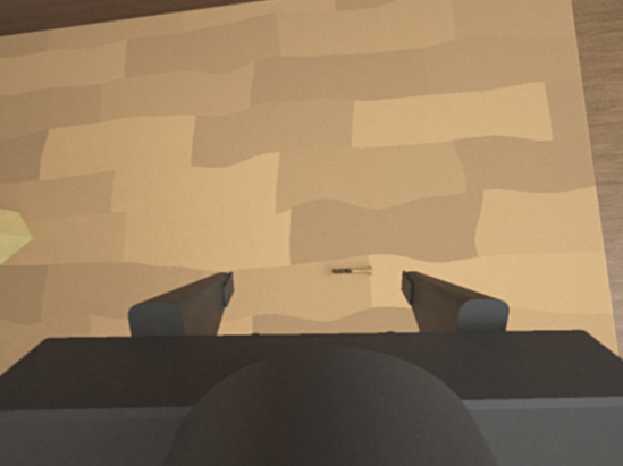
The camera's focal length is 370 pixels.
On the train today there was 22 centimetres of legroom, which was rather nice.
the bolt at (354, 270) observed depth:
34.6 centimetres
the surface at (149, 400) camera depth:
7 centimetres
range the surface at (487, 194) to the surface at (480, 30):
16.9 centimetres
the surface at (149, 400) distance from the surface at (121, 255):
37.4 centimetres
